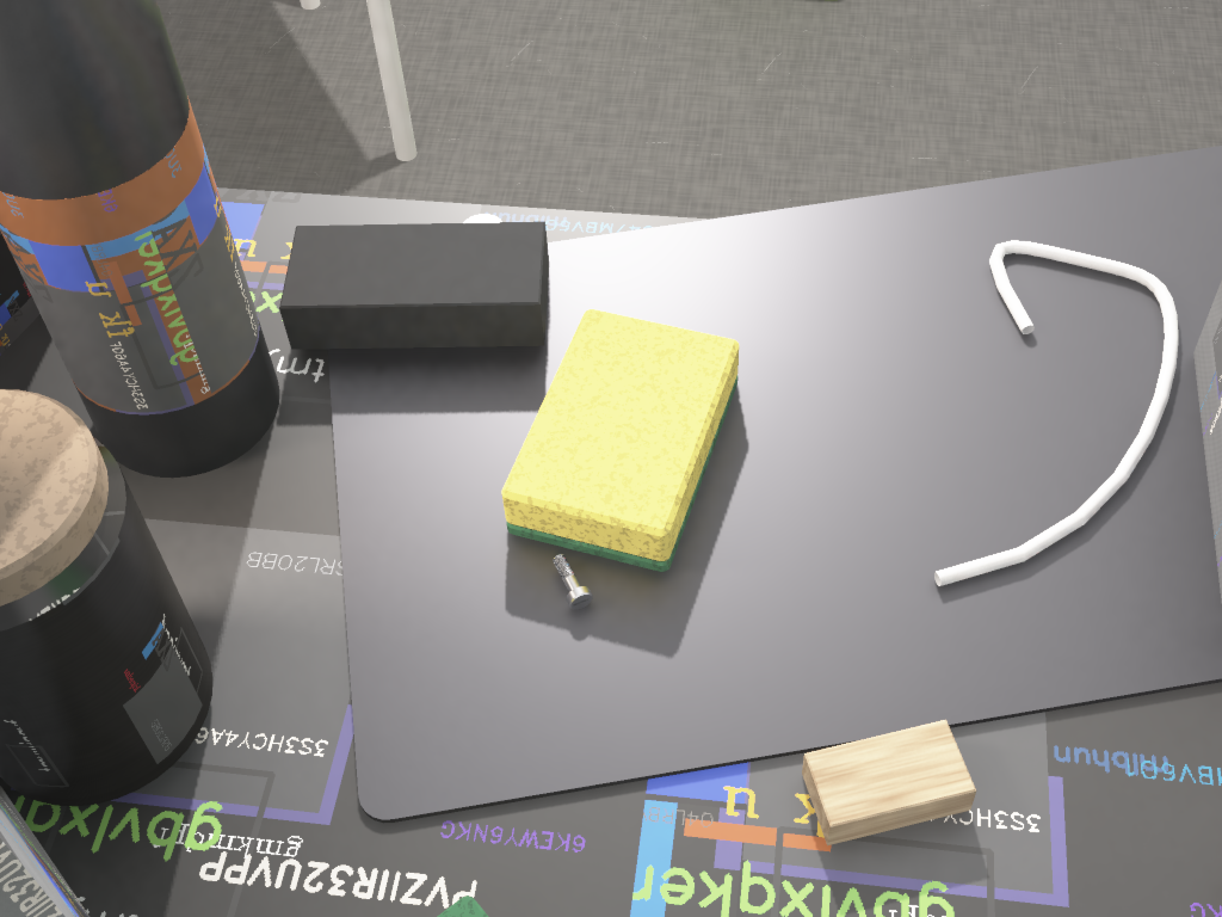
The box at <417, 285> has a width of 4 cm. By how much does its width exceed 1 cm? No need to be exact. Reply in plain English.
Going by the figure you gave, it's 3 cm.
